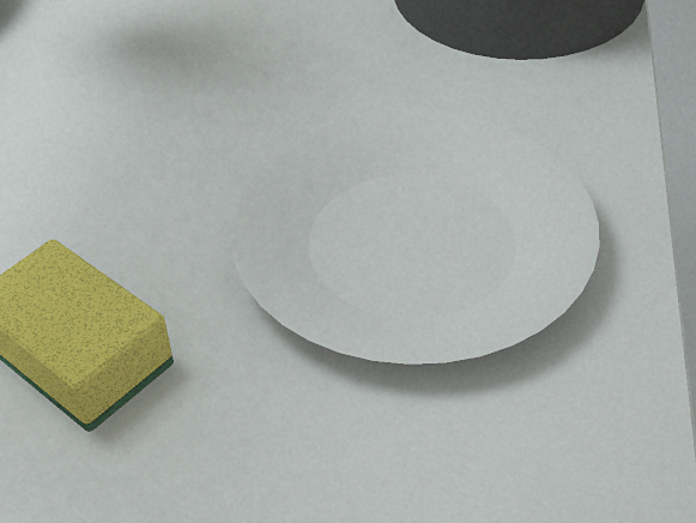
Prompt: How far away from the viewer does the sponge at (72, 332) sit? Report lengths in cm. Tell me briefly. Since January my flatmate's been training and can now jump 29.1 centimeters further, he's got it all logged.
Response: Somewhere near 61.9 centimeters.

